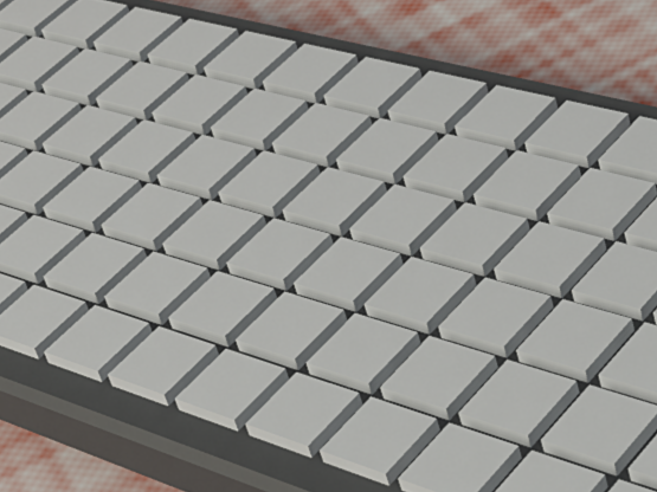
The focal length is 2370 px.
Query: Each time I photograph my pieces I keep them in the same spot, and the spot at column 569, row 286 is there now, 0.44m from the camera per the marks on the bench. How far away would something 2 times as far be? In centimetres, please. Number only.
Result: 88
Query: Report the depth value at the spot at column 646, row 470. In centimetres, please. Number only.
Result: 39.3
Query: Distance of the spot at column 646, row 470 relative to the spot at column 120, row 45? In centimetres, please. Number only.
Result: 20.5
